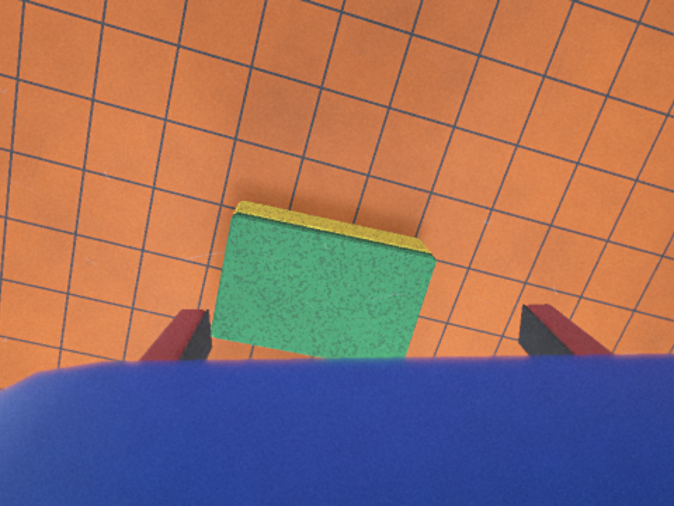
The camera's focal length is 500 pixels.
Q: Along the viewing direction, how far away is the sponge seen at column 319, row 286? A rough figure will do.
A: 0.22 m
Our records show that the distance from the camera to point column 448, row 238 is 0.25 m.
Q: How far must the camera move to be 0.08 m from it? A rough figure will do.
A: 0.17 m
